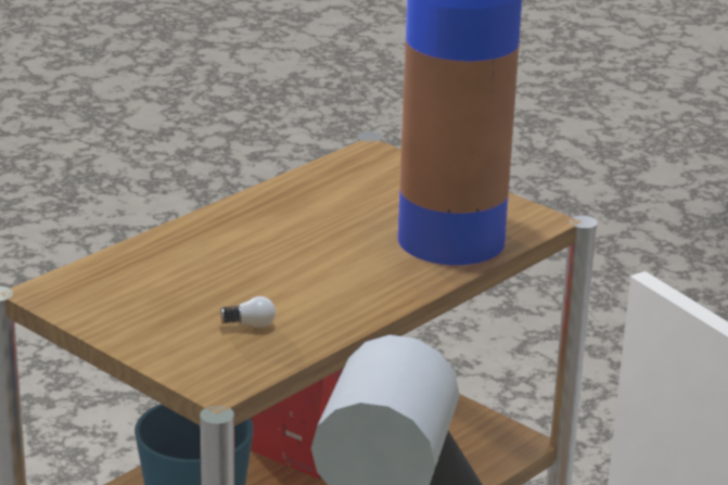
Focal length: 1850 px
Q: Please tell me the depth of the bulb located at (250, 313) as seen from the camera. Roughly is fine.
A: 118 cm
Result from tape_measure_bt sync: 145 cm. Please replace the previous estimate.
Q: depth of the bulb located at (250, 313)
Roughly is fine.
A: 145 cm
